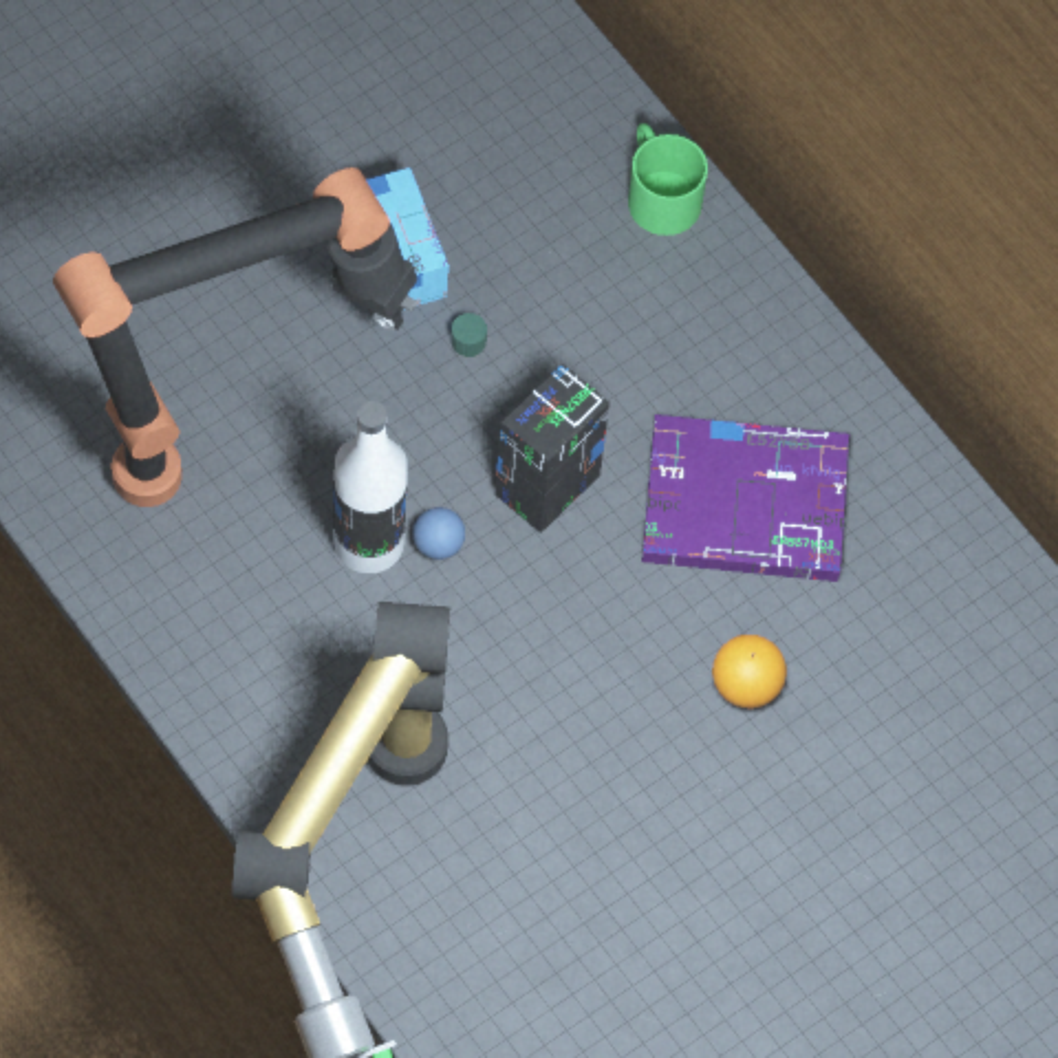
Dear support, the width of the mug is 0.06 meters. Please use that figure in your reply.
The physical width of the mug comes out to 0.06 meters.
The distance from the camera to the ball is 3.32 meters.
